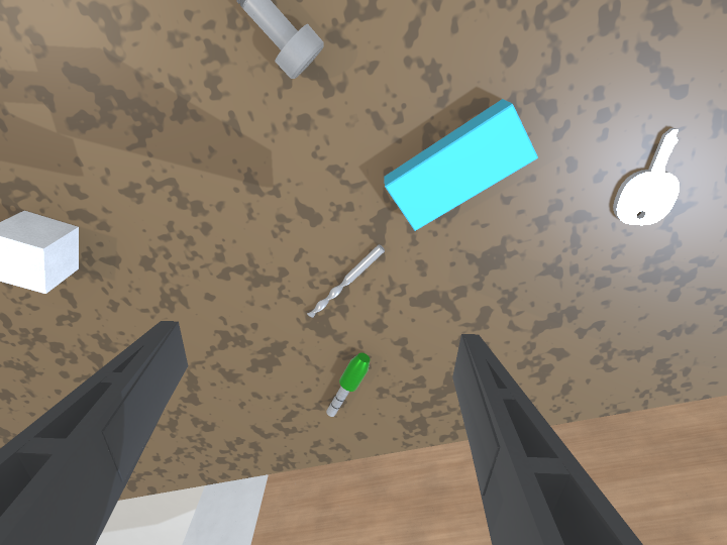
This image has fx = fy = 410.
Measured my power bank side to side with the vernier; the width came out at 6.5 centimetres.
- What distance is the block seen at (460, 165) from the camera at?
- 17.6 centimetres
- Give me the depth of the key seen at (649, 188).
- 19.1 centimetres
